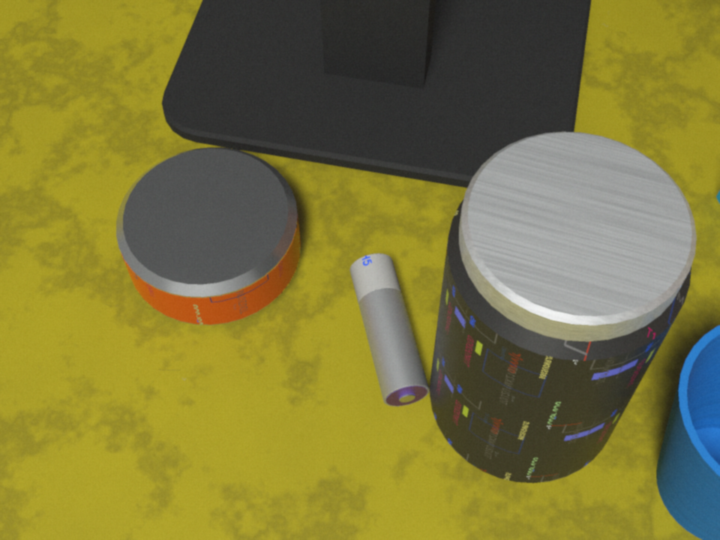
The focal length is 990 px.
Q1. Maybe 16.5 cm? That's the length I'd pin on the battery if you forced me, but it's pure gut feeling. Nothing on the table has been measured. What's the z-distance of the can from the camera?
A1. 45.3 cm

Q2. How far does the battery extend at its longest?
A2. 7.3 cm

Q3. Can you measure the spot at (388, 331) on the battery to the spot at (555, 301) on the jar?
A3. 14.3 cm

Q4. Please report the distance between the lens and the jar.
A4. 30.8 cm

